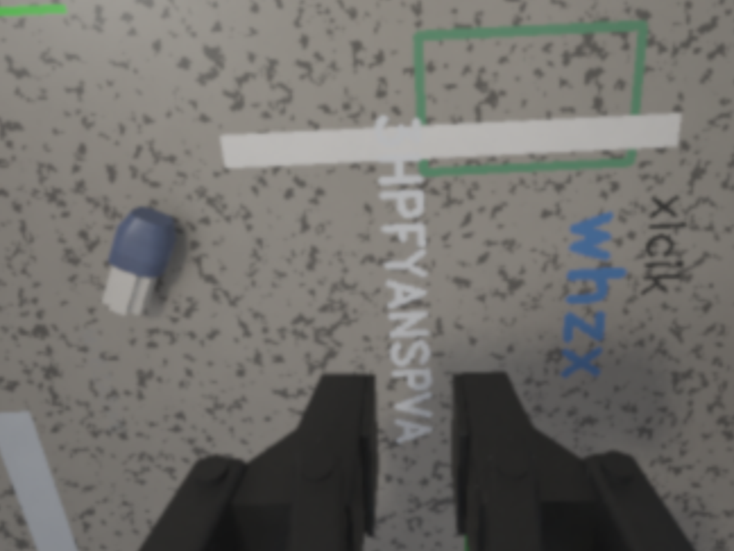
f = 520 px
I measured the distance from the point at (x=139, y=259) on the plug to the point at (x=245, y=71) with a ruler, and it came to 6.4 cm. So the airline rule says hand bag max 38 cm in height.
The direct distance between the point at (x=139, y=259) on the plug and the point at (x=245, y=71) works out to 6.4 cm.
